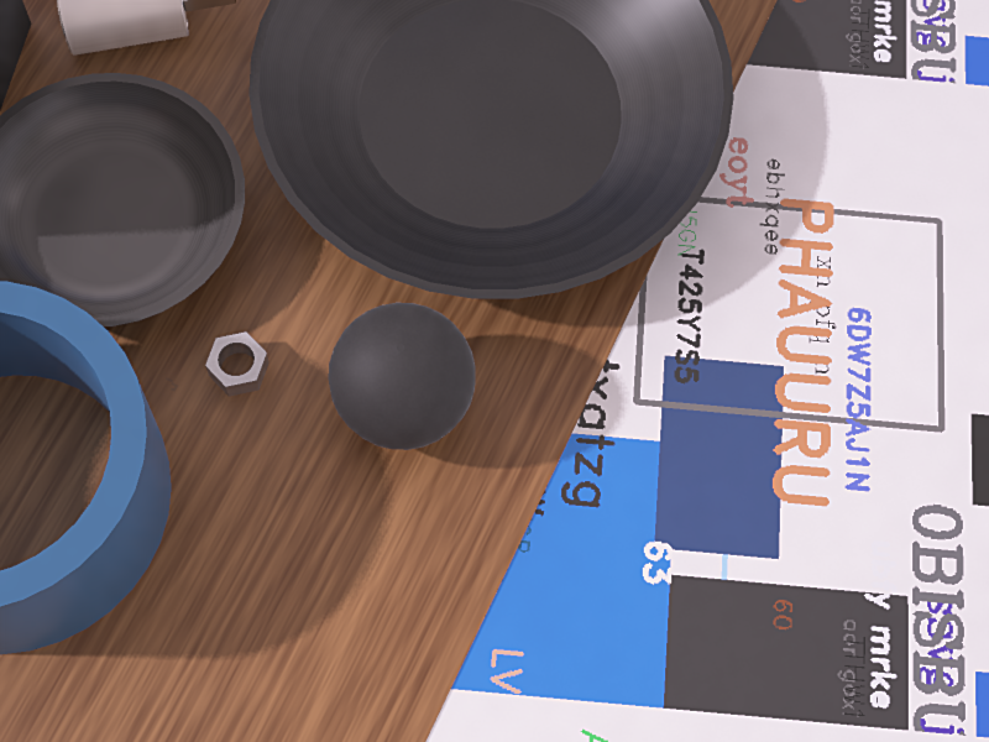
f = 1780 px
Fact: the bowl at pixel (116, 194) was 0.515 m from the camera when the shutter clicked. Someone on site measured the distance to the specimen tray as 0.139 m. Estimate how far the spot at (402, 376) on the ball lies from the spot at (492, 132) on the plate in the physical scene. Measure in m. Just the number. 0.101
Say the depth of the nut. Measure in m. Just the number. 0.498
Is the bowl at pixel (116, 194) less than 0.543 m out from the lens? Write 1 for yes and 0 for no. 1
